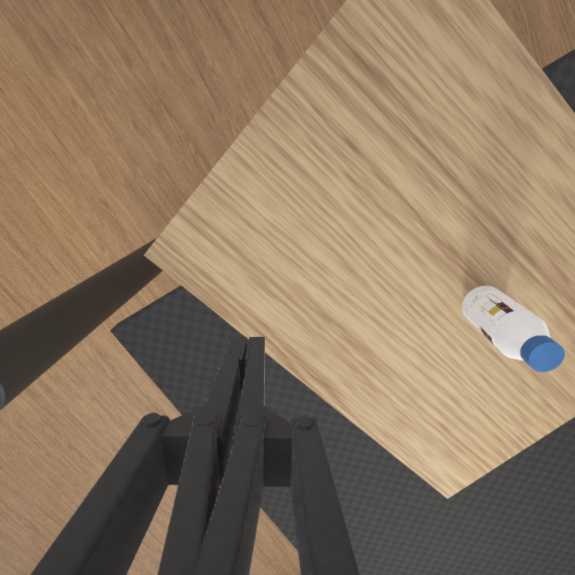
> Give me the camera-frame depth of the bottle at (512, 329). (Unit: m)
0.332
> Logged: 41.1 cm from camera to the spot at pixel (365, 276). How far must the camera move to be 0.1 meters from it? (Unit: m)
0.311
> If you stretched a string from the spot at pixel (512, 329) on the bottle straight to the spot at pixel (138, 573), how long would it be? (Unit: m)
2.488
